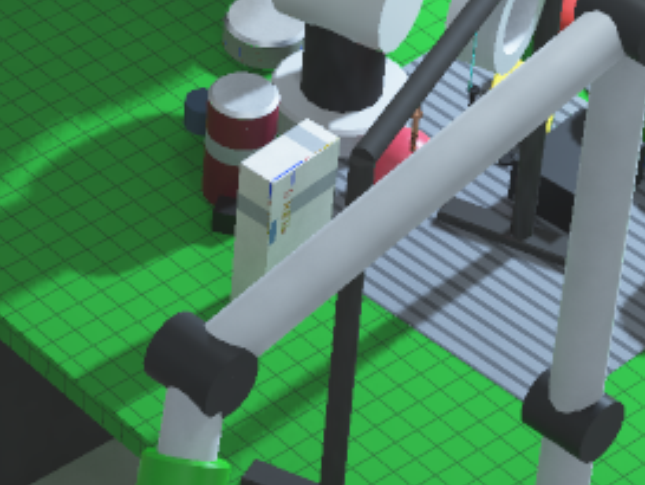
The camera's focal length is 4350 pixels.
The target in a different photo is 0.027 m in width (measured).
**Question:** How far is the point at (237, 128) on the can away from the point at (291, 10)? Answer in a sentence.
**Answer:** They're about 0.14 m apart.

